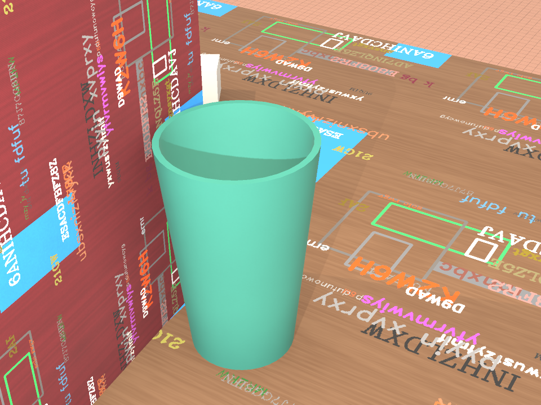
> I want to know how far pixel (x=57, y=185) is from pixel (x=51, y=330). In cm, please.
6.2 cm.
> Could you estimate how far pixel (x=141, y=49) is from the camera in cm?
36 cm.
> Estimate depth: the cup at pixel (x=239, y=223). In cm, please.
35.6 cm.
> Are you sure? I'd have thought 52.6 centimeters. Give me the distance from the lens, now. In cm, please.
35.6 cm.
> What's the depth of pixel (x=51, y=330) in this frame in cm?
35.2 cm.
